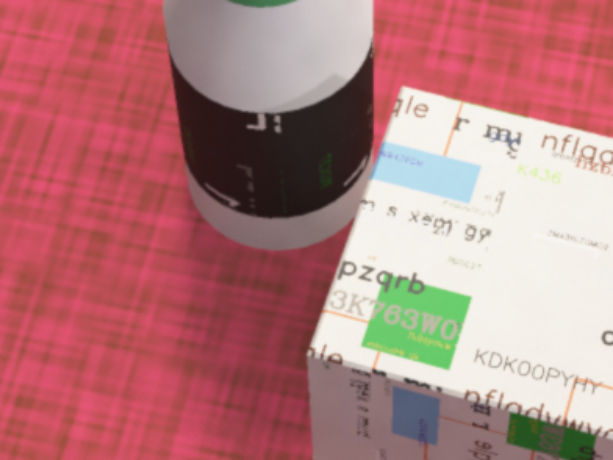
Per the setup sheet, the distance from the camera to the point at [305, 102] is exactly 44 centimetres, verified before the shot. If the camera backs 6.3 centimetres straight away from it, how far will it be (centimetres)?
50.3 centimetres
